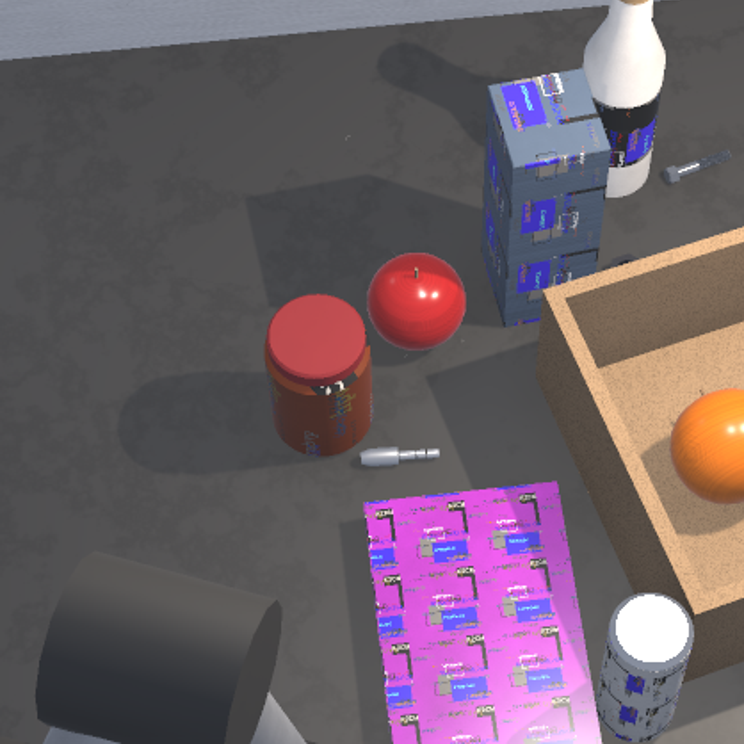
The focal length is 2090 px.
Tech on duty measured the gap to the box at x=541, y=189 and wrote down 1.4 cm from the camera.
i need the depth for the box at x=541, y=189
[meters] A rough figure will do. I think there's been a mix-up: it looks like 1.4 m, not 1.4 cm.
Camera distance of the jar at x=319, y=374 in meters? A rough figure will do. 1.4 m.
